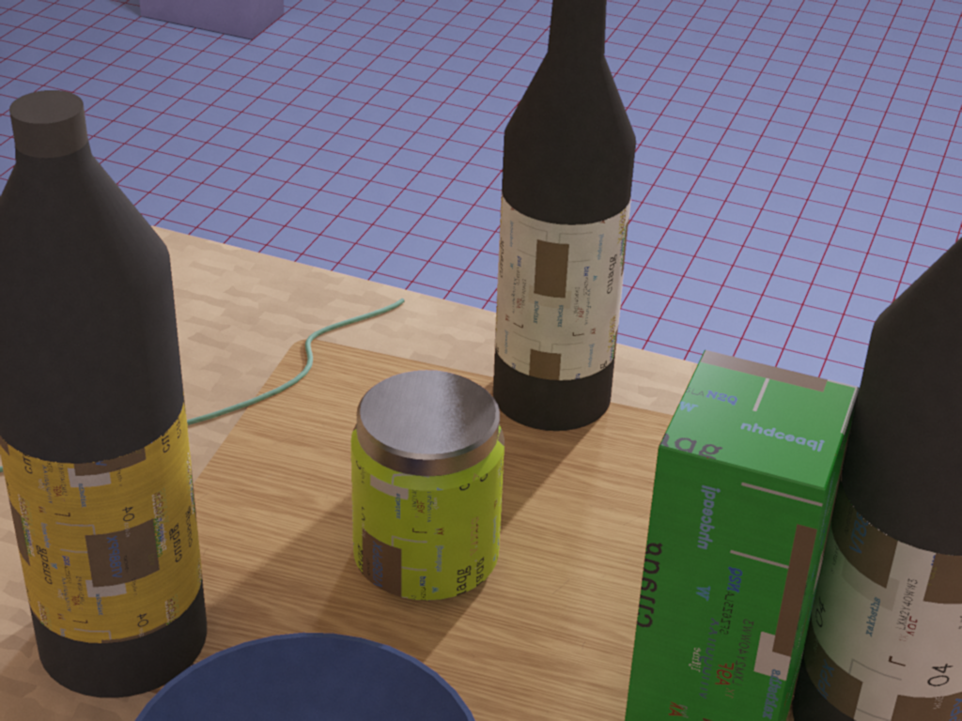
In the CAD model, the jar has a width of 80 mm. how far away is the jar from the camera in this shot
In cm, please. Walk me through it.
Physical size = 8.0 cm, as given
Edges: (351, 484), (502, 484)
Size in the image = 502 - 351 = 151 px
Focal length: about 1610 px
Distance = focal length * physical size / size in the image = 1610 * 8.0 / 151 = 85.3 cm
